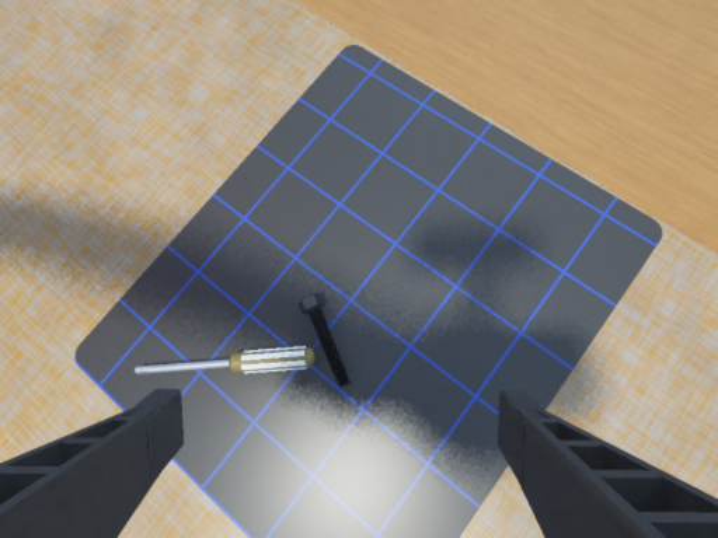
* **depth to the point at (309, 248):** 0.32 metres
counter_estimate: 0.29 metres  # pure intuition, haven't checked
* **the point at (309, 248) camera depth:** 0.32 metres
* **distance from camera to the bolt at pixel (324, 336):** 0.29 metres
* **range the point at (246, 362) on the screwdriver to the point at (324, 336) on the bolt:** 0.06 metres
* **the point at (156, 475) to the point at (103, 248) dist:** 0.26 metres
